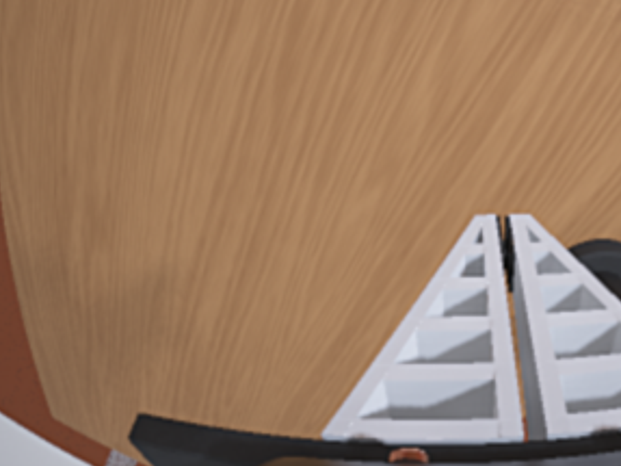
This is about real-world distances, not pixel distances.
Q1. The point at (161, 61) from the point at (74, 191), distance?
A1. ~20.1 cm

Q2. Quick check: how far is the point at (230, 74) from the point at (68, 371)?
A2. 65.5 cm

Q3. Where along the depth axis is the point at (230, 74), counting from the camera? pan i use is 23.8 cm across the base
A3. Around 37.1 cm.

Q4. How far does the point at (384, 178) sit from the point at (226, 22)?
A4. roughly 17 cm

